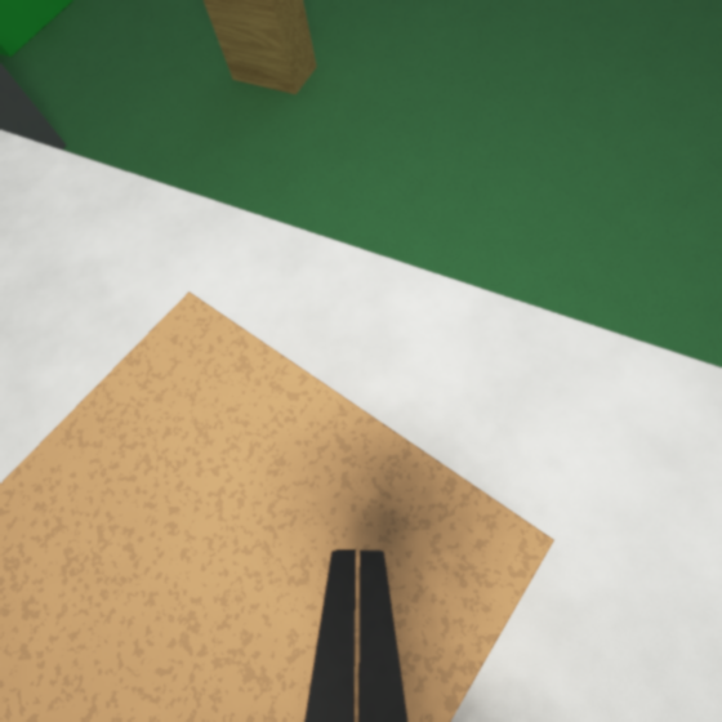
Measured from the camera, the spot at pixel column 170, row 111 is 144.7 cm away.
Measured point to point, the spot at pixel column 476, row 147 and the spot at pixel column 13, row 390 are 118.2 cm apart.
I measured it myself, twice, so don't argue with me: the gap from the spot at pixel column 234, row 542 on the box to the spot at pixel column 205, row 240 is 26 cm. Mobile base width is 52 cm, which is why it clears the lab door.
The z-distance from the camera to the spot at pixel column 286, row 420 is 24.7 cm.
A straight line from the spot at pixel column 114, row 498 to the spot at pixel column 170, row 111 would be 151.8 cm long.
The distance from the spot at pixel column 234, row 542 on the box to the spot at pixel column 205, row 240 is 26 cm.
